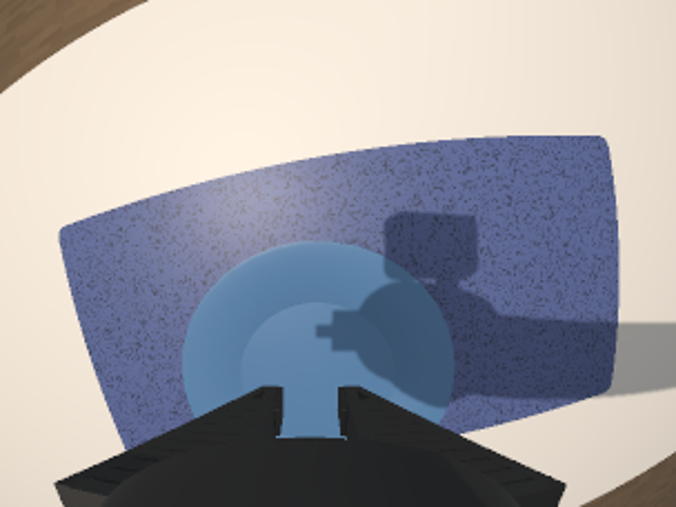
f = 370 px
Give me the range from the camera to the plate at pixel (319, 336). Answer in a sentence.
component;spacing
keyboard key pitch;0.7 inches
It's 10.2 inches away.

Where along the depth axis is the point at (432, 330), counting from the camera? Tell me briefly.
9.9 inches from the camera.

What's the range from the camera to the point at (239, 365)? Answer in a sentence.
It's roughly 10.2 inches from the lens.

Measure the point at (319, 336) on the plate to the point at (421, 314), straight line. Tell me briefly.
Roughly 2.9 inches in a straight line.

